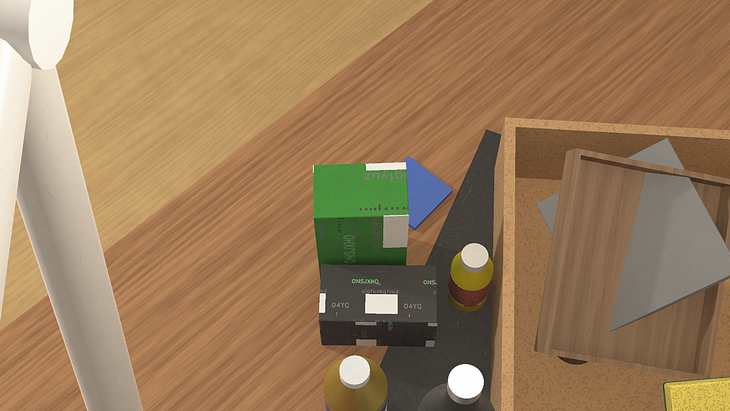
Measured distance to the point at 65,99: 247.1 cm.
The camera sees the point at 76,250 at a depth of 80.9 cm.
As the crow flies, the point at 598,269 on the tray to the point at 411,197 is 28.9 cm.
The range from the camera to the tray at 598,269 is 118 cm.
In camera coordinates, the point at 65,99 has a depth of 247.1 cm.
